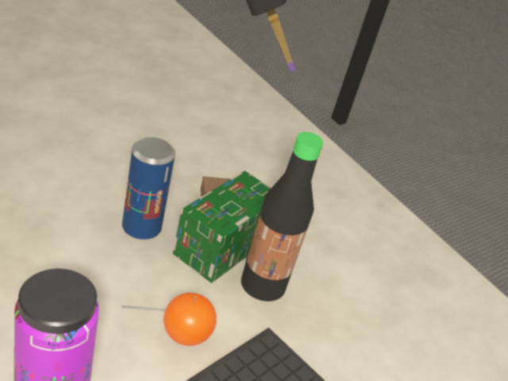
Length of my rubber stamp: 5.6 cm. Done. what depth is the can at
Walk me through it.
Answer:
True size ≈ 5.1 cm
Edge pixels: (127, 185), (168, 192)
Size in the image = √((168 − 127)² + (192 − 185)²) = 42 px
Focal length ≈ 710 px
Depth = focal length × true size / size in the image = 710 × 5.1 / 42 = 86.2 cm
